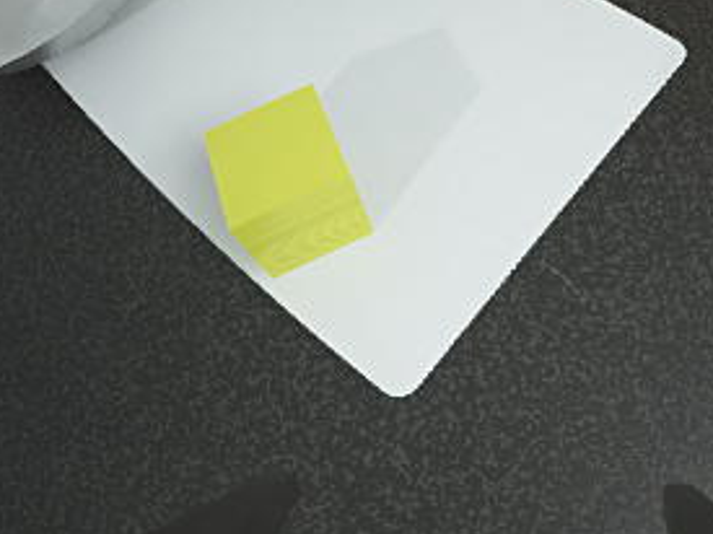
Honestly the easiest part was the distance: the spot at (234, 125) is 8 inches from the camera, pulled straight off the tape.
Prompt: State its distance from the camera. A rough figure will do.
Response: 8 inches

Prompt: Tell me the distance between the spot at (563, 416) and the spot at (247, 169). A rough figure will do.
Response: About 5 inches

